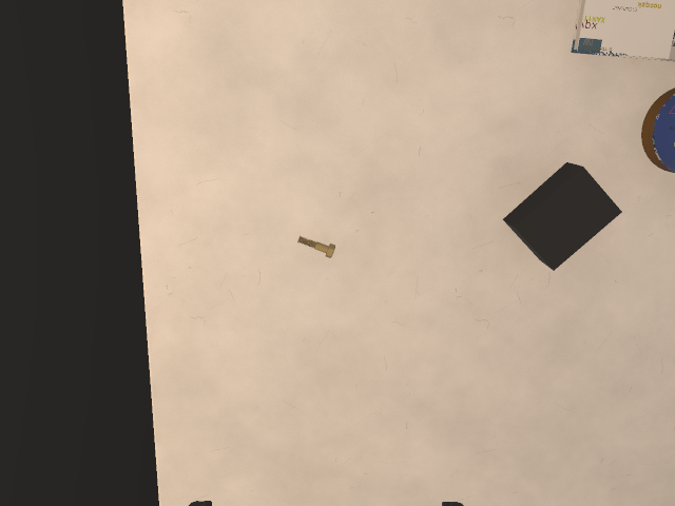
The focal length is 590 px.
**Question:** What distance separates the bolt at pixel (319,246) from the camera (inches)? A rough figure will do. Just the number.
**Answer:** 17

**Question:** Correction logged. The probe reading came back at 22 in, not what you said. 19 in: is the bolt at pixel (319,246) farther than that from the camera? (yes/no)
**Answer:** yes

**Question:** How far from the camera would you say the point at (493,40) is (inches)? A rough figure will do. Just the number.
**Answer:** 21

